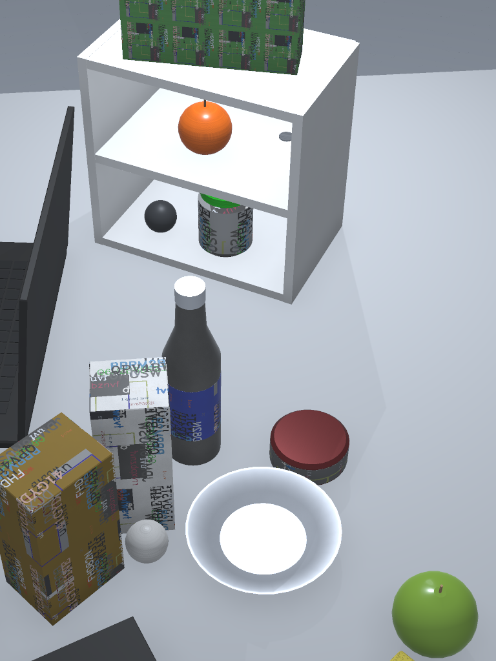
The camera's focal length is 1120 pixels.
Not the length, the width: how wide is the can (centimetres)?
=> 8.6 cm.
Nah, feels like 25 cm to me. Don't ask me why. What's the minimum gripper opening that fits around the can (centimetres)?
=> 8.6 cm.
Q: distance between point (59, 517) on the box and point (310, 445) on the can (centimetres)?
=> 31.5 cm.
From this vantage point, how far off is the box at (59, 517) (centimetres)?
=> 97.5 cm.
